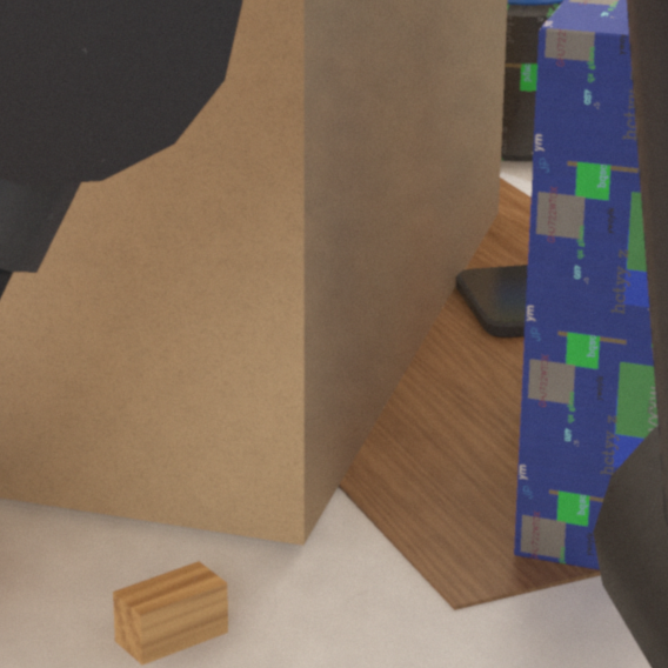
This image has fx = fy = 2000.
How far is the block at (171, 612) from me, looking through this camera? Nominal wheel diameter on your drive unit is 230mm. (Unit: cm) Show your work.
Physical size ~ 4.3 cm
Opposite edges: (114, 633), (227, 592)
Apparent size = sqrt((227 - 114)**2 + (633 - 592)**2) = 120 px
Distance from the camera = focal length * physical size / apparent size = 2000 * 4.3 / 120 = 71.7 cm
